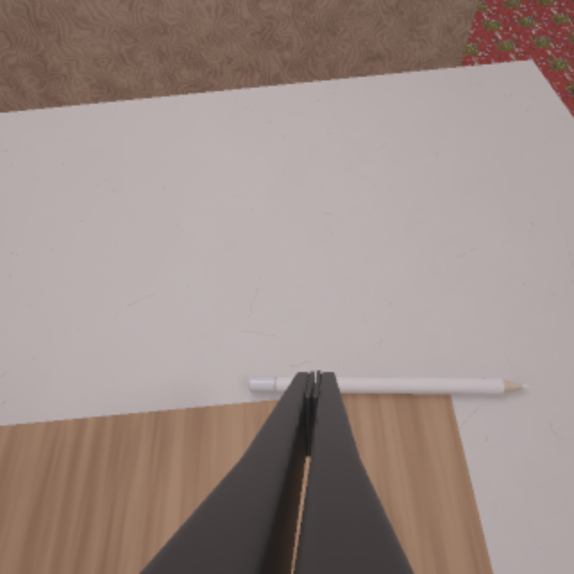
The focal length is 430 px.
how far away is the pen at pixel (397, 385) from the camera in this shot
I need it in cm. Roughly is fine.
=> 19
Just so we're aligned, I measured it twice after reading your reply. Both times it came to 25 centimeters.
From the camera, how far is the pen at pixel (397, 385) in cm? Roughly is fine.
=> 25
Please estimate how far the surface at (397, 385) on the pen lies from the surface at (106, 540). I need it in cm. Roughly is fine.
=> 17
